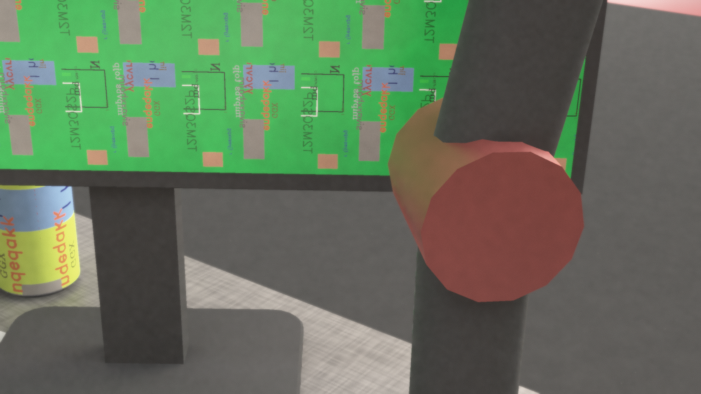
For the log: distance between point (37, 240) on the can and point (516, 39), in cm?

46.8 centimetres

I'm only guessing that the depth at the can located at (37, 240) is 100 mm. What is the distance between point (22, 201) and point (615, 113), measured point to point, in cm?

276.5 centimetres

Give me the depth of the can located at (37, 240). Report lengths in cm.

75.3 centimetres

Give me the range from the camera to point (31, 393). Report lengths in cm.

63.9 centimetres

